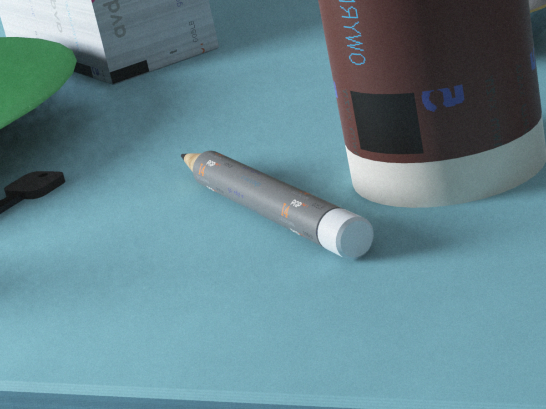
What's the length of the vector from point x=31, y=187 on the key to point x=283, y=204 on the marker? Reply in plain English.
They're about 5 inches apart.
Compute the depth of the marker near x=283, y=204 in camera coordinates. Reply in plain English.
Approximately 14.5 inches.
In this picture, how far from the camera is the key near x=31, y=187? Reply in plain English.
I'd say 17.9 inches.
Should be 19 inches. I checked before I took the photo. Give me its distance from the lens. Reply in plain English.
That's 19 inches.
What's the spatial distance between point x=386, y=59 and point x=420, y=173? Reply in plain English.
Straight line: 1.6 inches.
